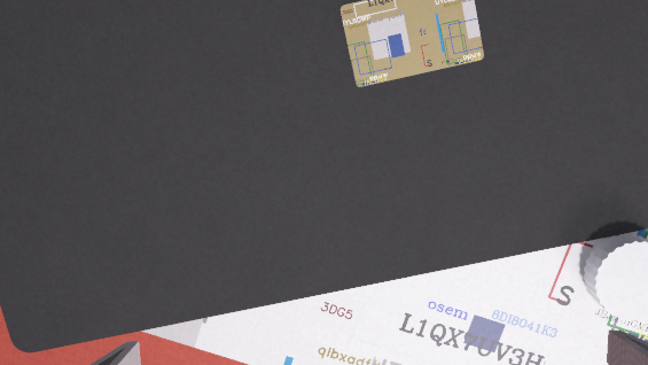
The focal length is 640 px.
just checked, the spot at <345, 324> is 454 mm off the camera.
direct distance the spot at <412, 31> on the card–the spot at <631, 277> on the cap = 218 mm
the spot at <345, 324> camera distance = 454 mm
